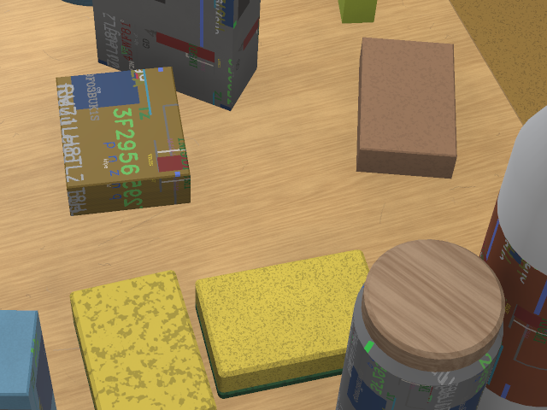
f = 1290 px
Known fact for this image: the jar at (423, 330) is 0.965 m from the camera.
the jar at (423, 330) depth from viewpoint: 0.965 m.
